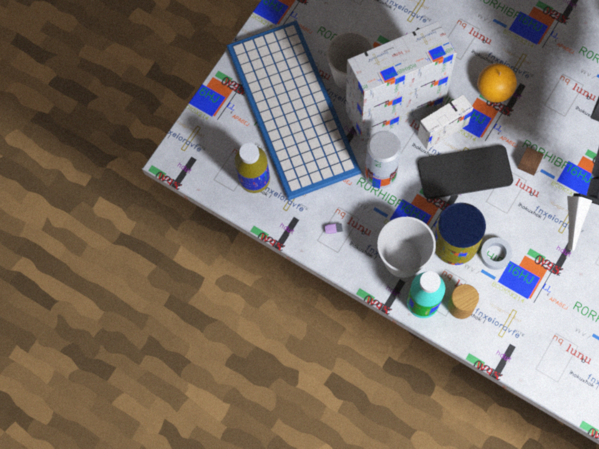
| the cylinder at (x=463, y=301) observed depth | 1.72m |
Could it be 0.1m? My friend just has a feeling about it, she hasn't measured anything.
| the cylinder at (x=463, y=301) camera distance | 1.72m |
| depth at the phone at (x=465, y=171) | 1.84m |
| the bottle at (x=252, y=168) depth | 1.76m |
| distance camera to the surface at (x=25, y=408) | 2.64m |
